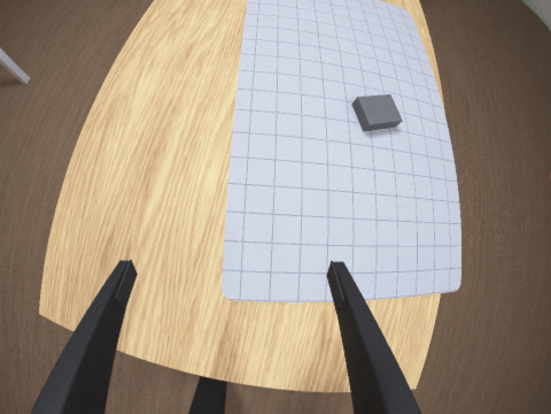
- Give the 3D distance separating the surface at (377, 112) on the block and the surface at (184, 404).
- 106.7cm
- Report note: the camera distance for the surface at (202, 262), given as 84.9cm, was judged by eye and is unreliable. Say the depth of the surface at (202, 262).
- 29.5cm
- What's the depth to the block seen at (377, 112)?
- 33.4cm
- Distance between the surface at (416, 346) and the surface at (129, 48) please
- 63.3cm
